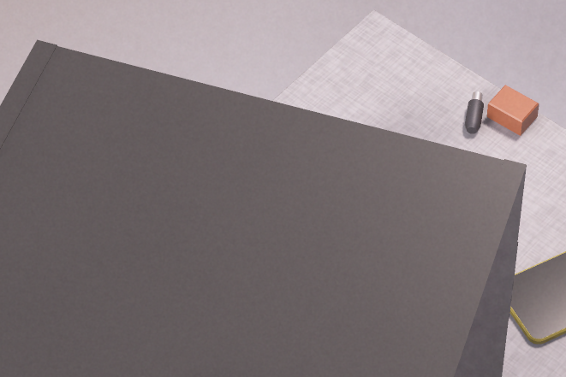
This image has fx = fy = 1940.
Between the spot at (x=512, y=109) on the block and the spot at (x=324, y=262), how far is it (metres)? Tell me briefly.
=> About 0.858 meters apart.
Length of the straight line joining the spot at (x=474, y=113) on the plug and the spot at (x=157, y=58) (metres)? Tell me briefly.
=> Roughly 1.225 meters in a straight line.
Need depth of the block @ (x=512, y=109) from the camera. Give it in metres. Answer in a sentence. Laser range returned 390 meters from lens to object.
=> Roughly 1.948 meters. The 390 meters figure must have the wrong number or unit.
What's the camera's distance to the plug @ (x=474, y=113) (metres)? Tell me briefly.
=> Depth: 1.957 meters.
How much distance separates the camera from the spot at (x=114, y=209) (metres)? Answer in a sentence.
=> I'd say 1.151 meters.
